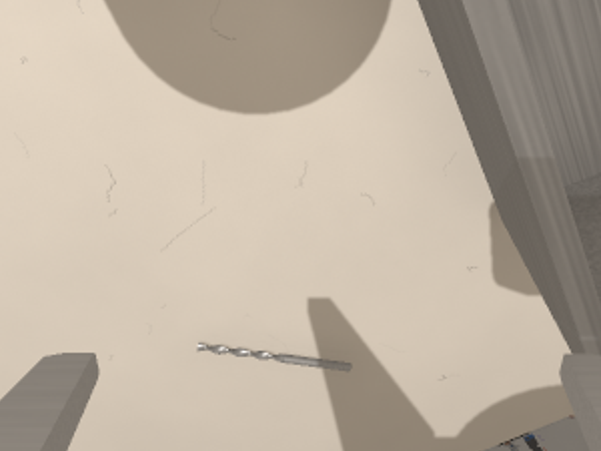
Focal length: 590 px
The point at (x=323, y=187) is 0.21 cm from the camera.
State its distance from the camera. 0.21 cm can't be right. It looks like about 18.6 cm.
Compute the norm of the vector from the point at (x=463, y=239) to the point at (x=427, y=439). I get 9.9 cm.
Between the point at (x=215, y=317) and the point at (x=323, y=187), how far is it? It comes to 6.5 cm.
